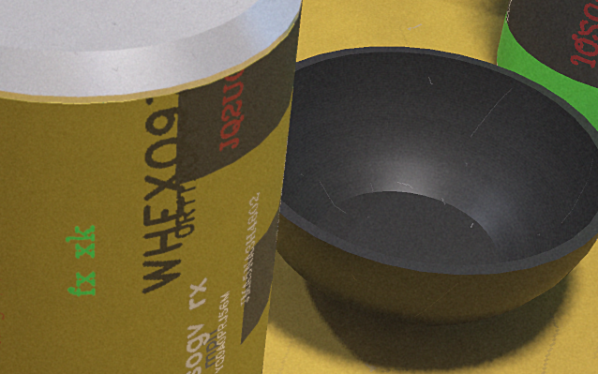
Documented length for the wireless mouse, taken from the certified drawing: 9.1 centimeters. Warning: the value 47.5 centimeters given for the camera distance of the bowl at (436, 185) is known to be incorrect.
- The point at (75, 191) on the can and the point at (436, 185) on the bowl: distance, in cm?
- That's roughly 18.3 centimeters.
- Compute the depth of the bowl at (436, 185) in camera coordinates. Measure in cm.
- The bowl at (436, 185) sits about 32.5 centimeters away.
